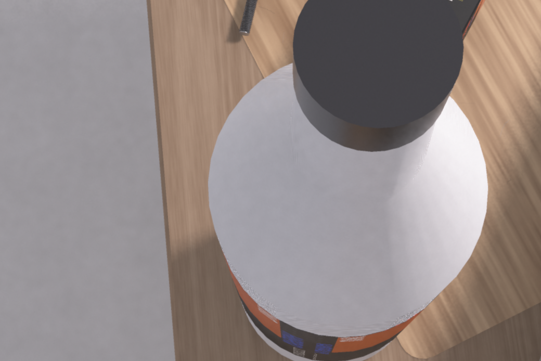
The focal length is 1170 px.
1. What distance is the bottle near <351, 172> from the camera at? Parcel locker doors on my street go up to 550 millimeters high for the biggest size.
Roughly 237 millimeters.
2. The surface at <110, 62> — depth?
Roughly 1424 millimeters from the viewpoint.
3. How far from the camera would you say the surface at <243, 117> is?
I'd say 306 millimeters.
